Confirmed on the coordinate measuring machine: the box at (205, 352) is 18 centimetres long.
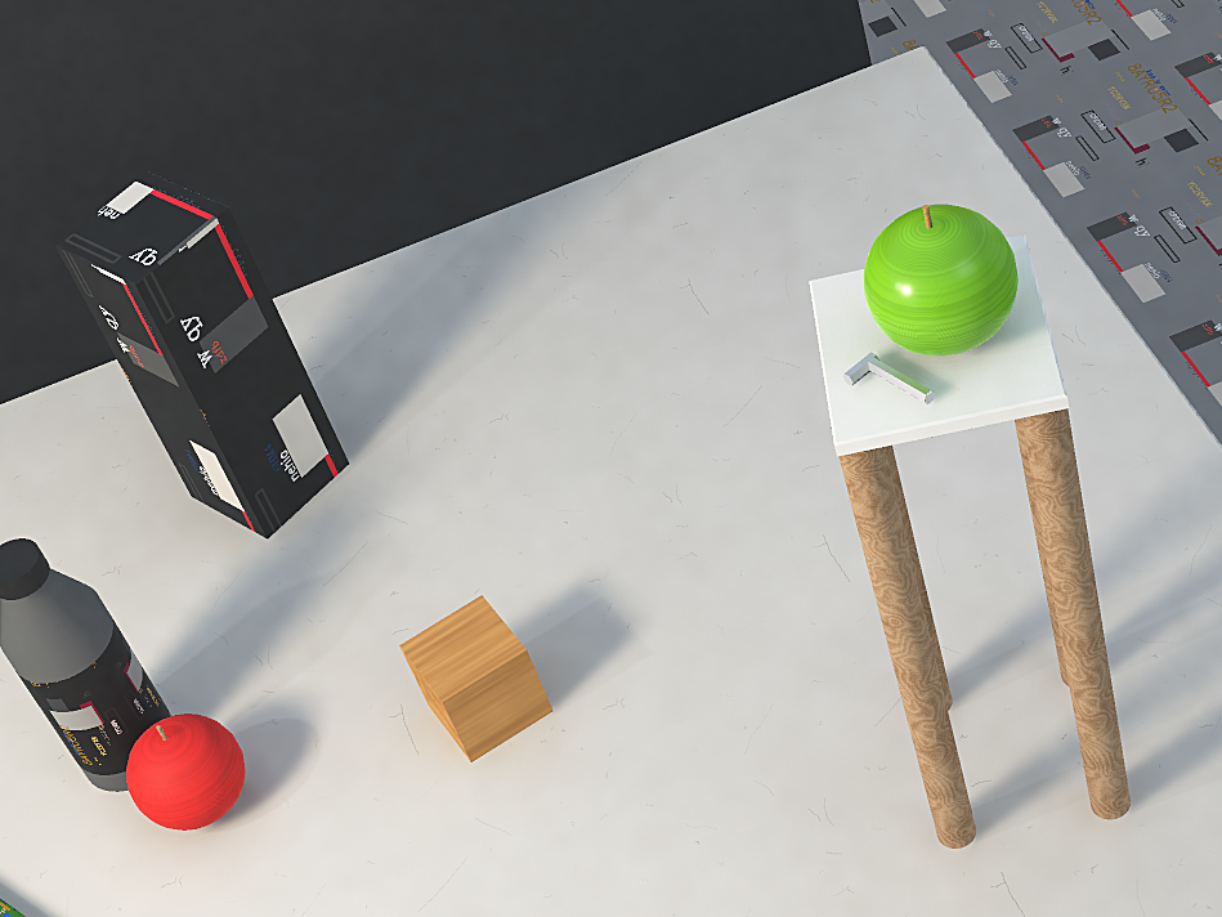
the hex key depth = 80 centimetres.
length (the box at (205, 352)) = 18 centimetres.
